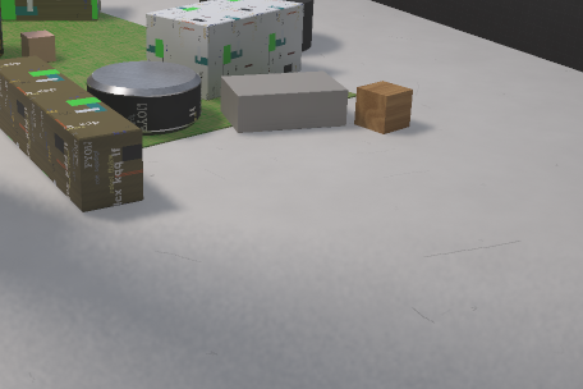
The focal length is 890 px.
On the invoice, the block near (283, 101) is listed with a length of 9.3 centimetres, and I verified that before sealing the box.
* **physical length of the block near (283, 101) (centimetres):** 9.3
